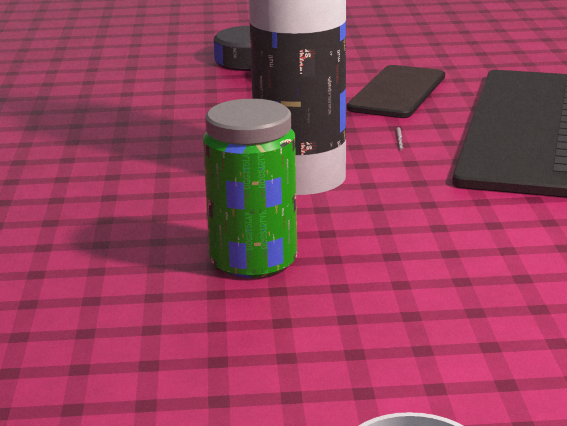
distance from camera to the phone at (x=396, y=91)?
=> 130.2 centimetres
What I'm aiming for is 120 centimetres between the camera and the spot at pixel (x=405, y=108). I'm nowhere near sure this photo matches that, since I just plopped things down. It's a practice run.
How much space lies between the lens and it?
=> 125.2 centimetres
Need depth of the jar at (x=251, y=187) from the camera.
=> 88.5 centimetres
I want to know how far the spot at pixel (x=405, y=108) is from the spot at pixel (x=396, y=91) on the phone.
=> 5.5 centimetres
